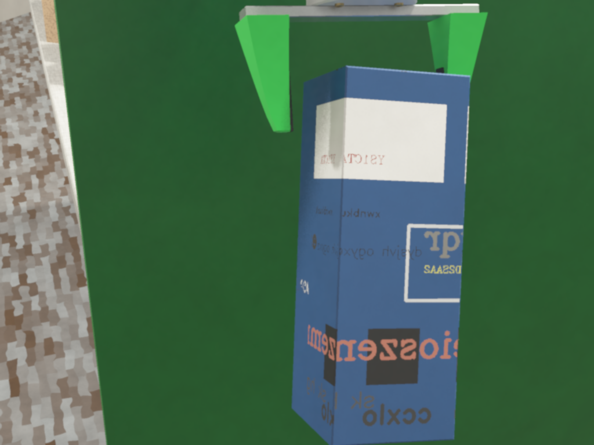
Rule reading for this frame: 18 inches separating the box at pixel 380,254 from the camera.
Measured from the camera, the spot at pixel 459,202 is 18.5 inches away.
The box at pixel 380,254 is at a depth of 18 inches.
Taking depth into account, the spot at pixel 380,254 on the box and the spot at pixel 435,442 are 22.2 inches apart.
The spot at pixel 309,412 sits 19.5 inches from the camera.
